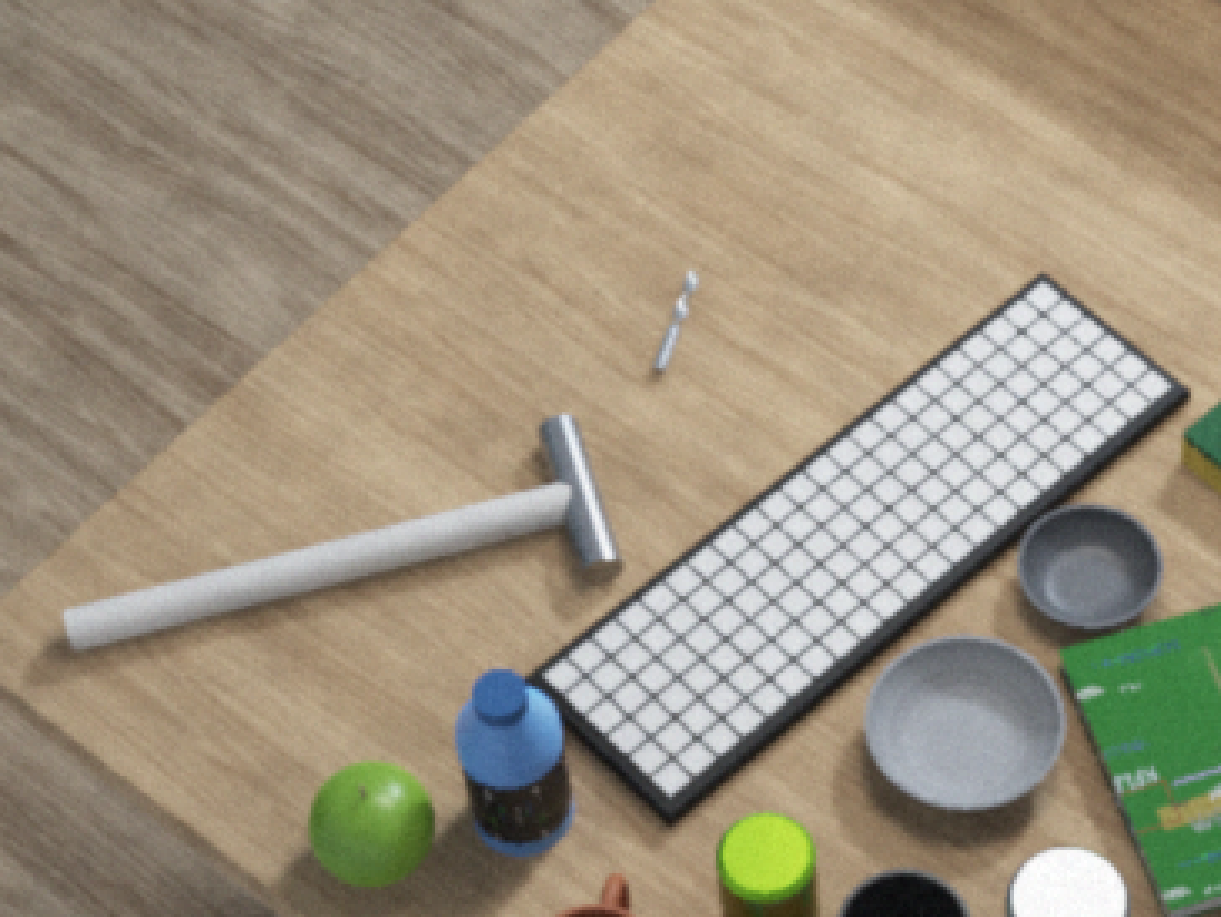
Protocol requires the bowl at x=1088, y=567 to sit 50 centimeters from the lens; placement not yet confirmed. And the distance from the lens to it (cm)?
197
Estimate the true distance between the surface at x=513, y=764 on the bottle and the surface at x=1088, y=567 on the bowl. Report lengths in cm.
39
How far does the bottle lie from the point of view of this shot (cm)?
179
